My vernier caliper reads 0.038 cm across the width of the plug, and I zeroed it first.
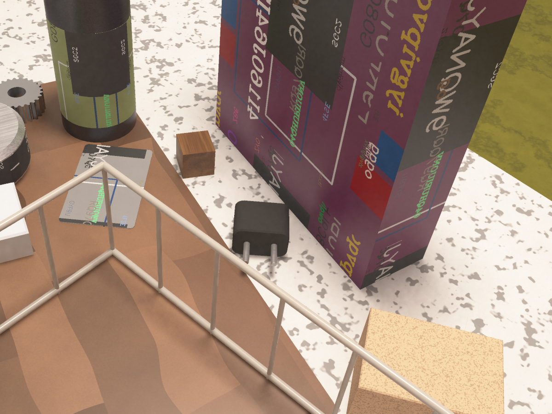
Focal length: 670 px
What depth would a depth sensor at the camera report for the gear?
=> I'd say 0.545 m.
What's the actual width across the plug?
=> That 0.038 cm doesn't fit this picture. I'd estimate 0.038 m.
